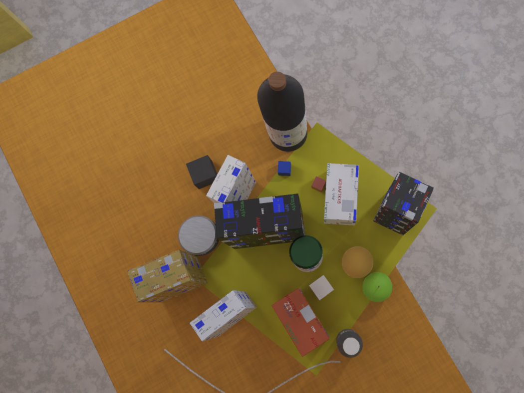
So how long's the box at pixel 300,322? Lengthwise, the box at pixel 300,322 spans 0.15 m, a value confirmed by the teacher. 0.15 m
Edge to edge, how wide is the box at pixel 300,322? 0.083 m
